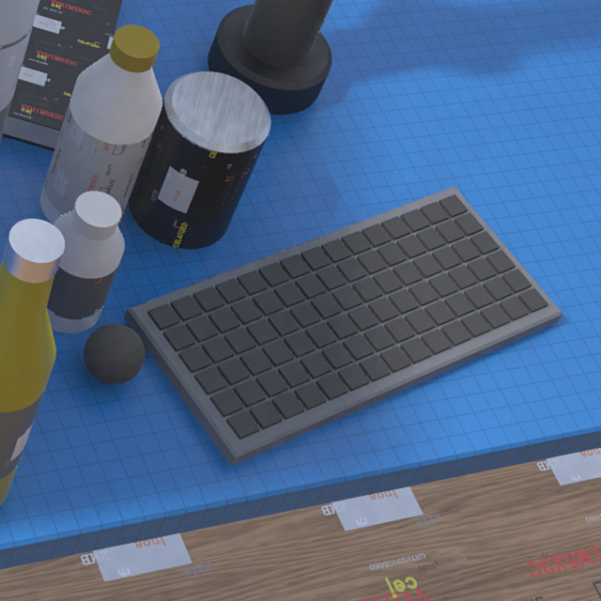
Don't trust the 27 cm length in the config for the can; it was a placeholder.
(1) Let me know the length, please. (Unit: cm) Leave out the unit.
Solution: 13
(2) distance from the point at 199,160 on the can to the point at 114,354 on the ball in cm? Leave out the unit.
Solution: 15
